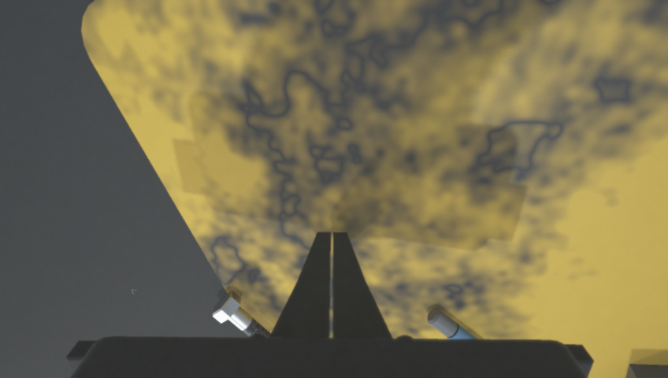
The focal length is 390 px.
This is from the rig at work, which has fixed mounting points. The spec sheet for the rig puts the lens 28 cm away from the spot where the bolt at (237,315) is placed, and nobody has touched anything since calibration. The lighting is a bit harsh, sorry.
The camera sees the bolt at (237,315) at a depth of 28 cm.
